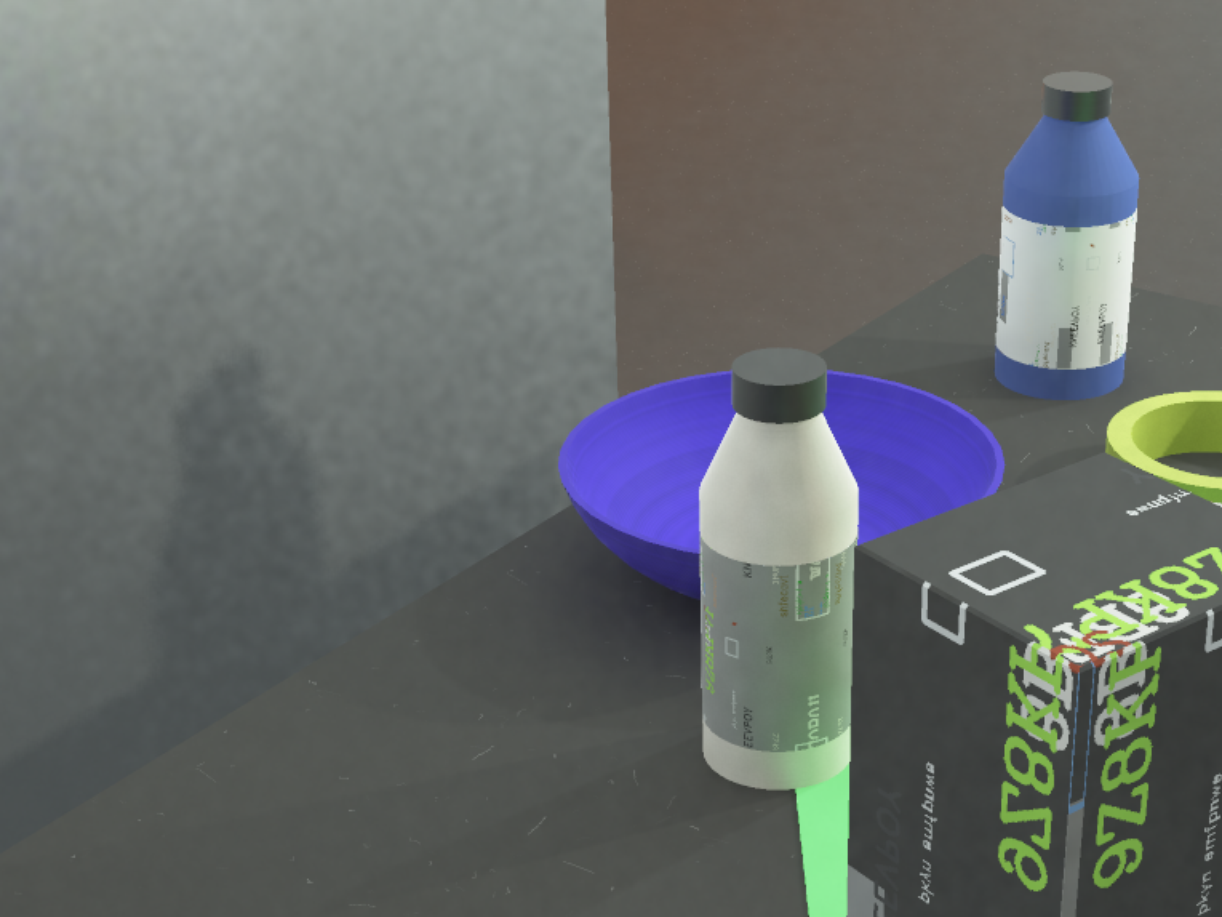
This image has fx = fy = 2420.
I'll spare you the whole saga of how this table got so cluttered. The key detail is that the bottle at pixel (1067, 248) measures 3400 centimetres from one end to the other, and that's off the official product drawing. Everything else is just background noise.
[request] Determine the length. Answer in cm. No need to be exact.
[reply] That 3400 centimetres doesn't fit this picture. I'd estimate 14 centimetres.
